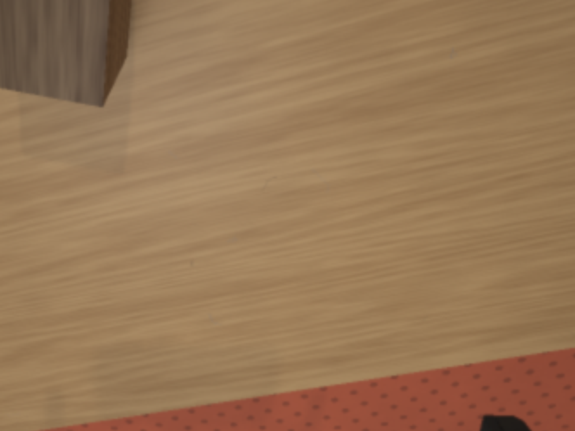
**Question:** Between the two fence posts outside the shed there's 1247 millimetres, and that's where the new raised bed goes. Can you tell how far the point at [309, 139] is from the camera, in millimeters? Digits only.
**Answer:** 173

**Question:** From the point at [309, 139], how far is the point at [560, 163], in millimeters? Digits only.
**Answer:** 79

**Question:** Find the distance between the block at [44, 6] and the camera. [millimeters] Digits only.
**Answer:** 114

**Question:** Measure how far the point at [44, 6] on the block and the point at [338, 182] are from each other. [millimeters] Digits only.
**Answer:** 102

